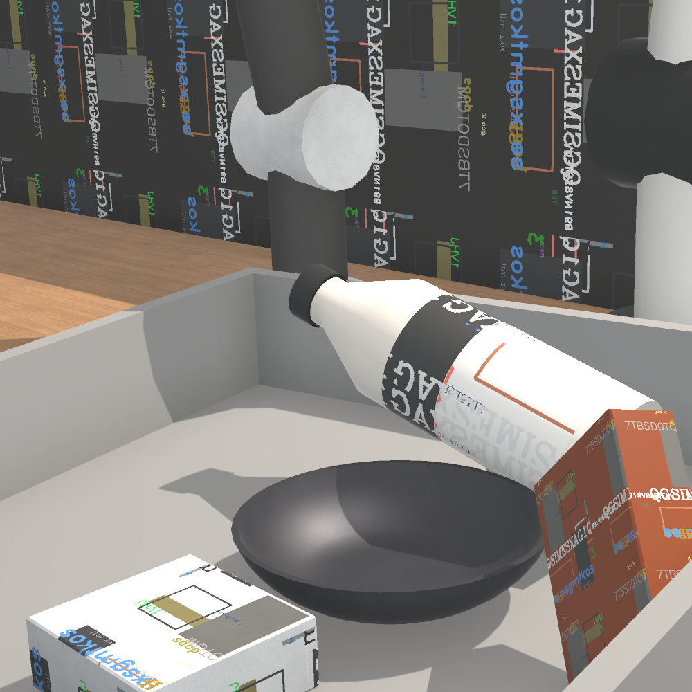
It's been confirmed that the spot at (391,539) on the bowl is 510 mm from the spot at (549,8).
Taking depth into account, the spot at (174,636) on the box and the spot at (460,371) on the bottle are 193 mm apart.
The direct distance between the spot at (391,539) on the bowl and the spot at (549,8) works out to 510 mm.
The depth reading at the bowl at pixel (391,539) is 633 mm.
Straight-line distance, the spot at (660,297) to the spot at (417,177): 342 mm.
